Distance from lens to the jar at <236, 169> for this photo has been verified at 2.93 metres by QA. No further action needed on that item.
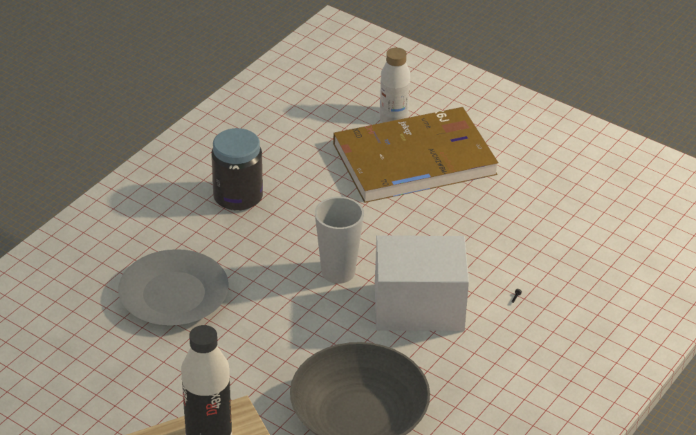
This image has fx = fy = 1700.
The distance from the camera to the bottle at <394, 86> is 3.13 metres.
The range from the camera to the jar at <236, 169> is 2.93 metres.
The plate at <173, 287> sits 2.84 metres from the camera.
